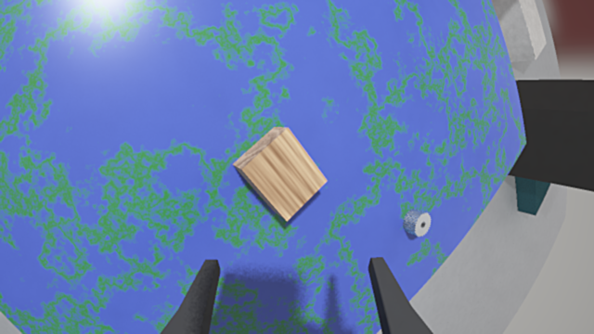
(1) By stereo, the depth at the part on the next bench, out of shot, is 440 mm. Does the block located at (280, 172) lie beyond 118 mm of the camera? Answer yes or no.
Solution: Yes
